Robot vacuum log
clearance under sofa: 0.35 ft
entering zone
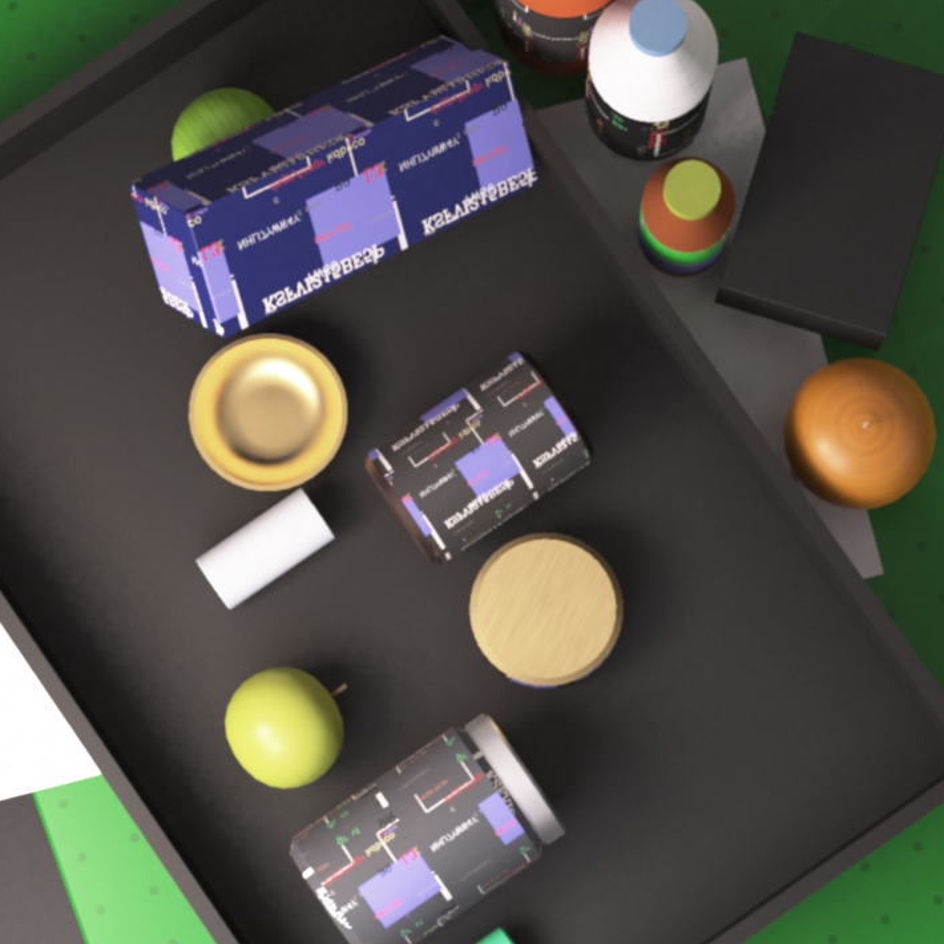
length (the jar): 0.4 ft
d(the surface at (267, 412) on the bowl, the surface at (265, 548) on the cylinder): 0.3 ft
